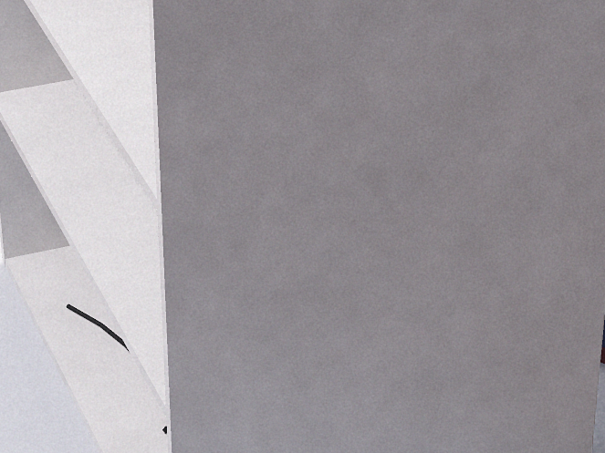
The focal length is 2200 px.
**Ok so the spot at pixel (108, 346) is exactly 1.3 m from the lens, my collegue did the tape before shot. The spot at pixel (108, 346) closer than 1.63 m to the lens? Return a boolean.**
true

